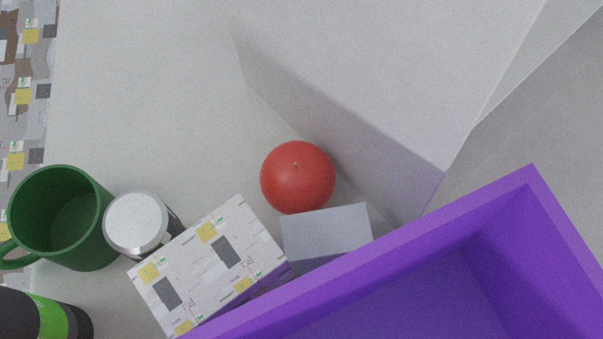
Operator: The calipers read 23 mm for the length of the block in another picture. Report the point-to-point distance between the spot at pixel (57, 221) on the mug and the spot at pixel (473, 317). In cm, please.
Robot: I'd say 42 centimetres.
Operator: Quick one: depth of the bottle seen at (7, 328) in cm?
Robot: I'd estimate 43.6 centimetres.
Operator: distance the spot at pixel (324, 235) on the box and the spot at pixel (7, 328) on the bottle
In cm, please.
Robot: I get 25.4 centimetres.
